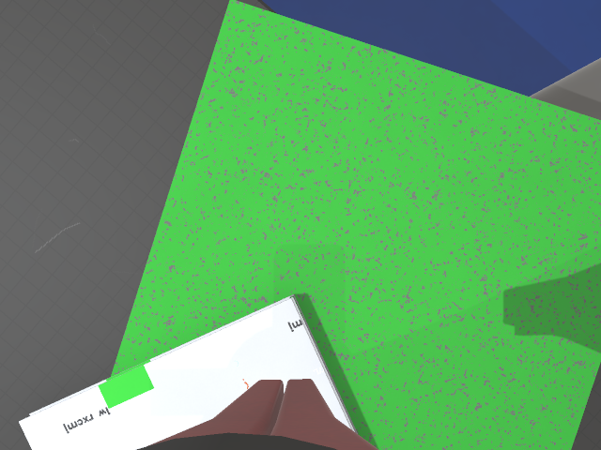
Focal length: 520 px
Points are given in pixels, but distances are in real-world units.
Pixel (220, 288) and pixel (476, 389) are 142 mm apart.
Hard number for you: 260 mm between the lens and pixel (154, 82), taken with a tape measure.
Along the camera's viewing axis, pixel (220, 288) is 261 mm out.
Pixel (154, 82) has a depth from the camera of 260 mm.
